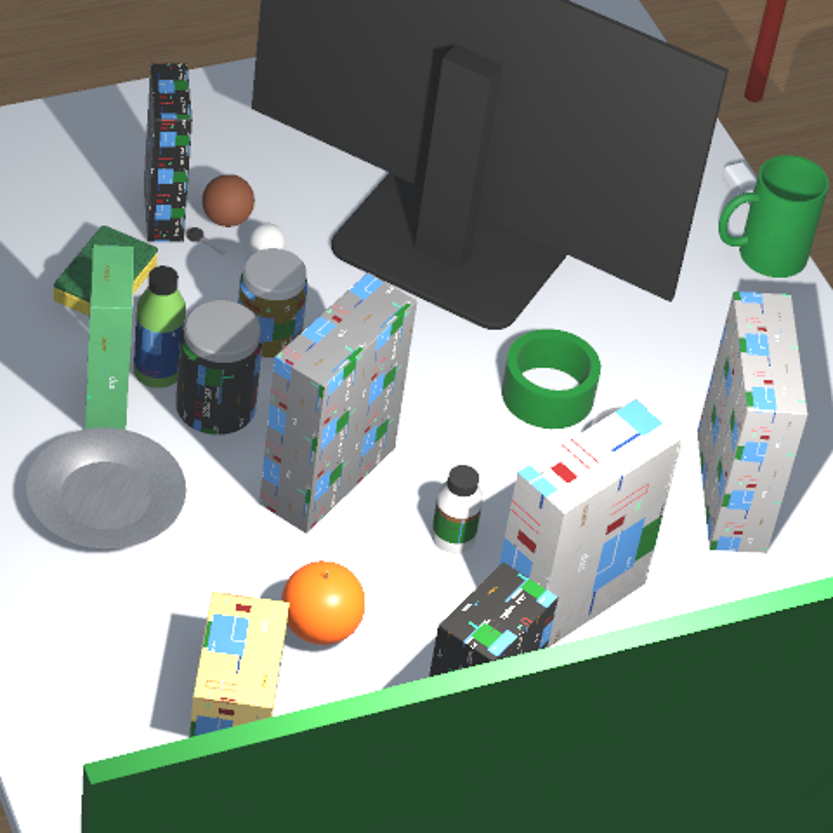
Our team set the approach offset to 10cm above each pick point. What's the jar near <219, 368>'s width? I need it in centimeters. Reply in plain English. Measured across, the jar near <219, 368> comes to 8cm.
